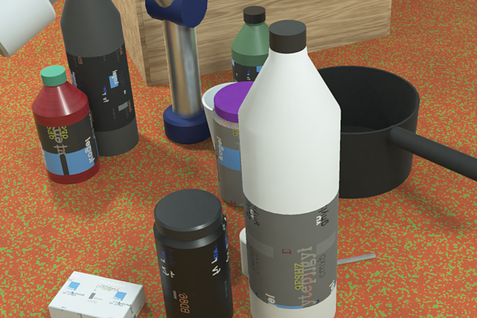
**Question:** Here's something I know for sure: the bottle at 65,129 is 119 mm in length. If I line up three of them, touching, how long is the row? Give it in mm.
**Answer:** It works out to 357 mm.

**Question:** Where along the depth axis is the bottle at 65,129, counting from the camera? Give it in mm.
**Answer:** The depth is 722 mm.

